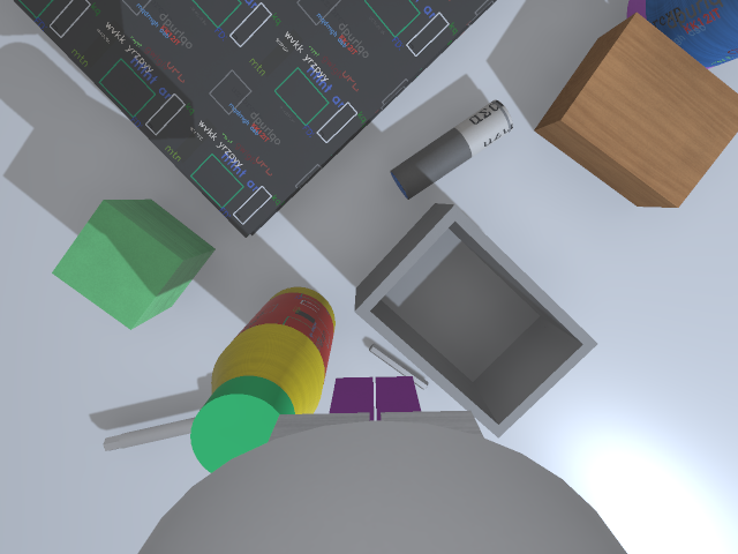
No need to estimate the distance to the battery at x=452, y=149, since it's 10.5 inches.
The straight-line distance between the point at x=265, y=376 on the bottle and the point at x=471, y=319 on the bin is 7 inches.
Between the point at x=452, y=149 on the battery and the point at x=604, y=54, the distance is 4 inches.
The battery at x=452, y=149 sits 10.5 inches from the camera.
